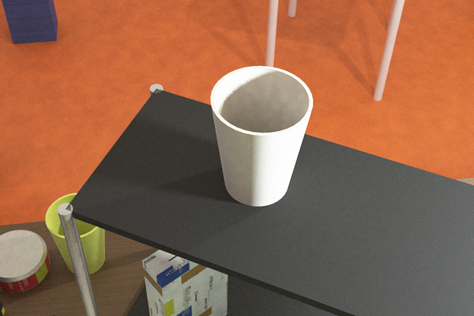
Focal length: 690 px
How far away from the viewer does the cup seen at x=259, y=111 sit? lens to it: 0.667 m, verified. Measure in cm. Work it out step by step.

Depth = 66.7 cm (given)
Answer: 66.7 cm
